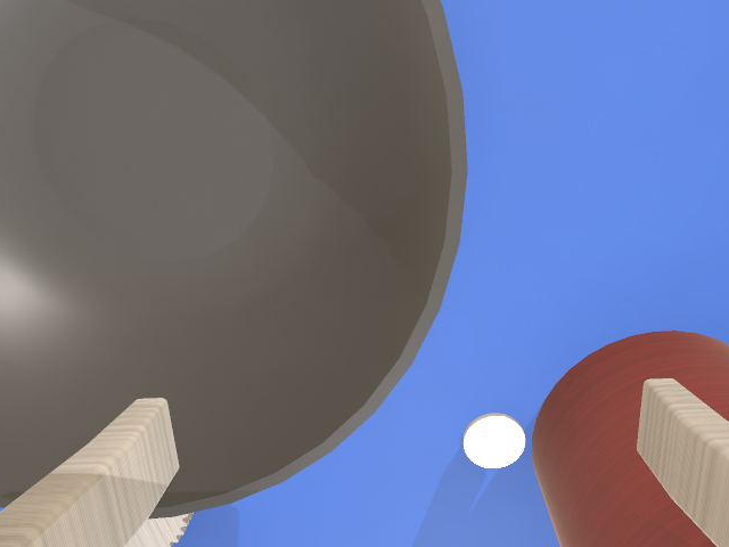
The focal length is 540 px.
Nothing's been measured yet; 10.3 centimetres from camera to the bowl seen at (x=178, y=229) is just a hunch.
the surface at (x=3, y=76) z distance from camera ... 15.2 centimetres
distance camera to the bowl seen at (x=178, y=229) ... 16.3 centimetres
